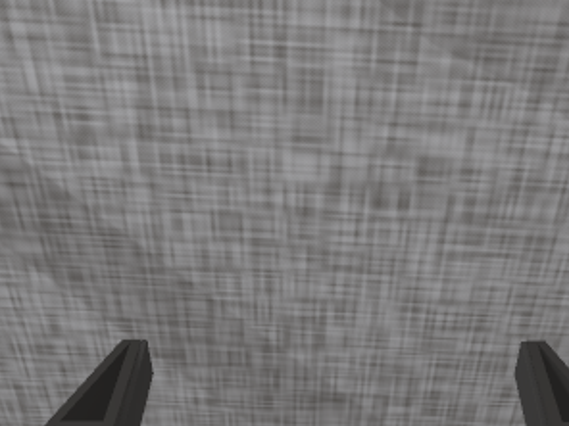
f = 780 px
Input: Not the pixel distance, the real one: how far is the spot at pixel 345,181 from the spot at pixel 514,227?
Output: Estimated: 8.9 cm.
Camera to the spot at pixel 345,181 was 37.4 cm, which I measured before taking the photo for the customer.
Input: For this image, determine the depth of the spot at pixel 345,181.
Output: 37.4 cm, going by the figure you gave.
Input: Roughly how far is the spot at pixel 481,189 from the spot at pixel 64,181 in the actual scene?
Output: Straight line: 20.1 cm.
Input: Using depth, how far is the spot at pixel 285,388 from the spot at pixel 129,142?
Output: I get 18.9 cm.
